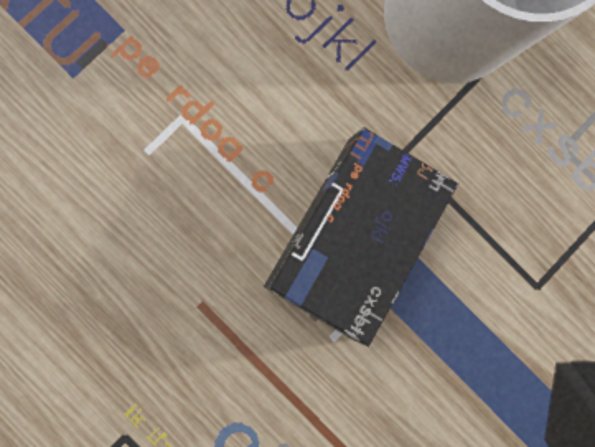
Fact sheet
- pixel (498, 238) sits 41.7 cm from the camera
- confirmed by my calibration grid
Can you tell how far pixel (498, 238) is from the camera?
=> 41.7 cm
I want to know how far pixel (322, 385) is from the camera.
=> 40.2 cm
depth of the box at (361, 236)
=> 37 cm
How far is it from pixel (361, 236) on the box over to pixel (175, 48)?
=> 13.1 cm
